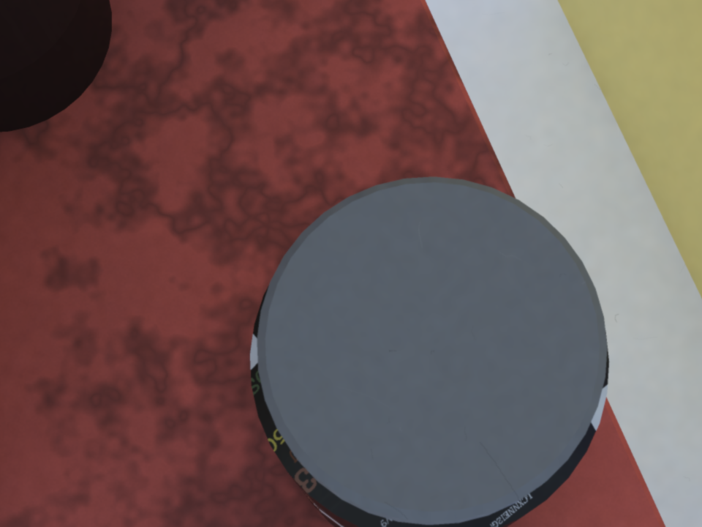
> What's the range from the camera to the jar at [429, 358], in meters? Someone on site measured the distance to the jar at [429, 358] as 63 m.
That 63 m doesn't fit this picture. I'd estimate 0.286 m.
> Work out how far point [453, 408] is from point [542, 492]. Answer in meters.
0.032 m
